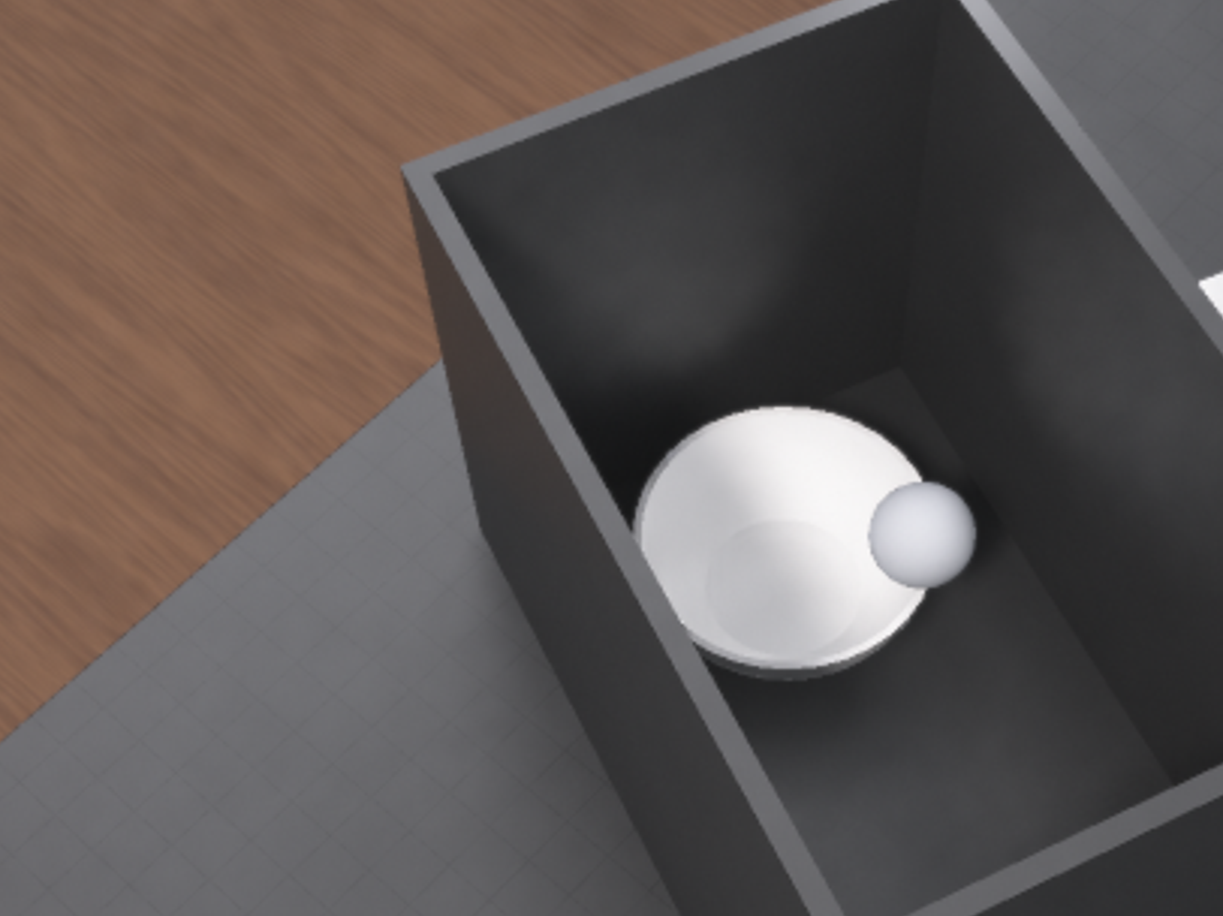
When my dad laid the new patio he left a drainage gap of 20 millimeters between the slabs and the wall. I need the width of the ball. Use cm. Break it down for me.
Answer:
Depth ≈ 74.9 cm
Edge pixels: (869, 534), (974, 534)
Apparent span = 974 - 869 = 105 px
Focal length ≈ 2050 px
Actual span = depth · apparent span / focal length = 74.9 · 105 / 2050 = 3.8 cm
